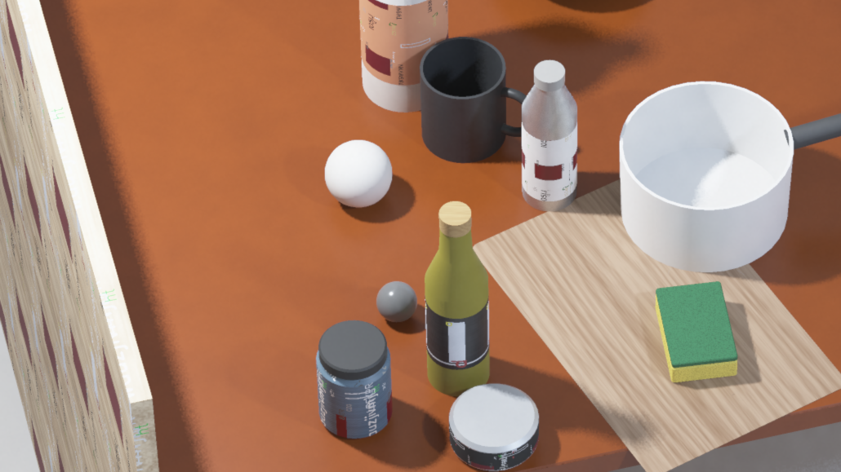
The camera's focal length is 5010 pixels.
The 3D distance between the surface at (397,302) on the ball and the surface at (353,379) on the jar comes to 0.16 m.
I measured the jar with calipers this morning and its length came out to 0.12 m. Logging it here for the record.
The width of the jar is 0.07 m.
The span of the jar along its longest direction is 0.12 m.
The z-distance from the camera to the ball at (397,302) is 5.04 m.
